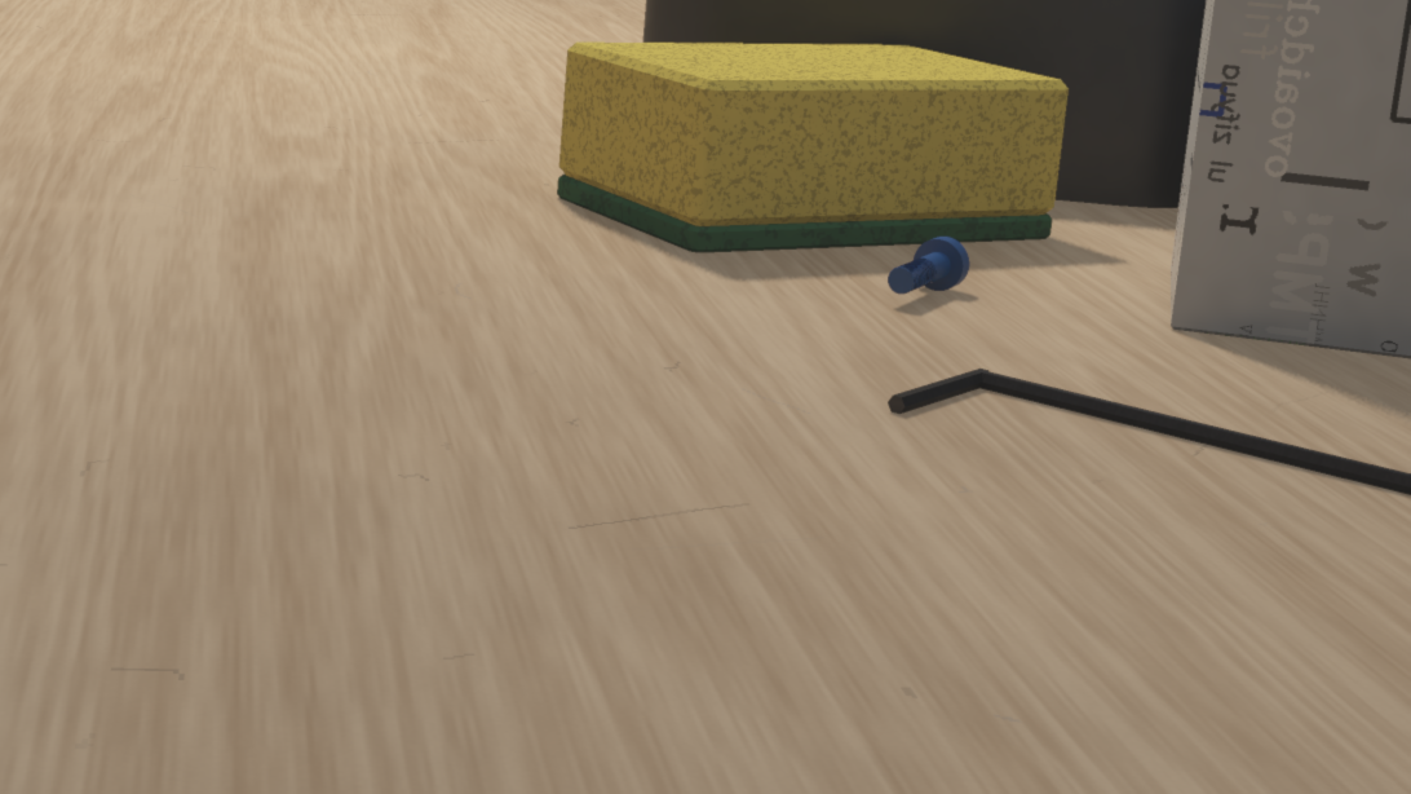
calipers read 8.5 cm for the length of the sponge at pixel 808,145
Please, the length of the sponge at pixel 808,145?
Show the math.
Actual size = 8.5 cm (from the question)
There's nothing to calculate: the length is 8.5 cm.
